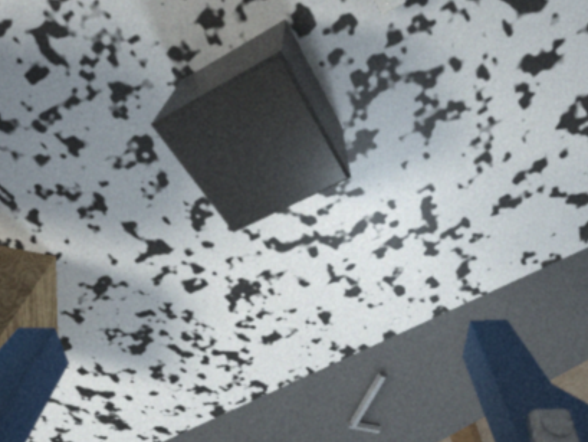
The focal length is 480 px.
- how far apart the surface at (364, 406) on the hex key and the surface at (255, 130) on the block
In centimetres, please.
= 21
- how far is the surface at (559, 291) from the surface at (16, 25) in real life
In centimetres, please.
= 27
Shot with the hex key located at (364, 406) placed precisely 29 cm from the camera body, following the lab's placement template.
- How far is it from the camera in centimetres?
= 29
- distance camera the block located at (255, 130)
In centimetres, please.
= 15
